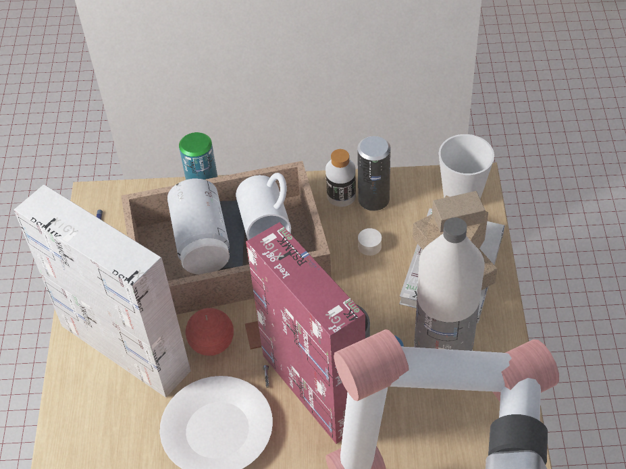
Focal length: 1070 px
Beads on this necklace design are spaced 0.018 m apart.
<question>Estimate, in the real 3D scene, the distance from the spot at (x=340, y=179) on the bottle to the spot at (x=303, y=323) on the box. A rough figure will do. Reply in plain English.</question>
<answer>In the real scene, the spot at (x=340, y=179) on the bottle and the spot at (x=303, y=323) on the box are separated by 0.4 m, point to point.</answer>
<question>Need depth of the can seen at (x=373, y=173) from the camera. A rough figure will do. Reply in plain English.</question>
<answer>The range from the camera to the can seen at (x=373, y=173) is 1.7 m.</answer>
